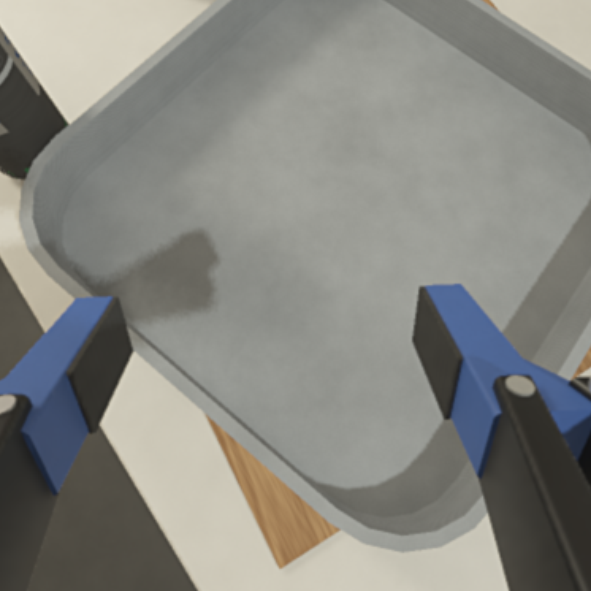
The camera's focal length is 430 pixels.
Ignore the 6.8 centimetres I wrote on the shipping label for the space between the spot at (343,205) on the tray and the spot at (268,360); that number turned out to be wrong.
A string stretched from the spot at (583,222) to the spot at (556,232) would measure 2.1 centimetres.
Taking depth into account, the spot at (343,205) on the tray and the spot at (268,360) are 11.1 centimetres apart.
